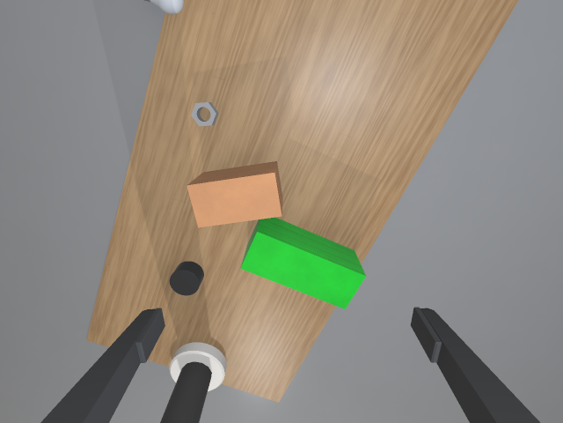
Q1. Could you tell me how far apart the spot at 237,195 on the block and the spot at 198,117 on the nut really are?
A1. 107 mm

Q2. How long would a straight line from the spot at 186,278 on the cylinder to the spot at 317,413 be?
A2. 359 mm

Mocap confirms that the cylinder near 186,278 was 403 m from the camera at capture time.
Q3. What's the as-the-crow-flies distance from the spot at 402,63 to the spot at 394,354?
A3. 430 mm

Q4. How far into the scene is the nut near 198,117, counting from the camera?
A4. 342 mm

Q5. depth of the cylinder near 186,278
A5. That 403 m doesn't fit this picture. I'd estimate 403 mm.

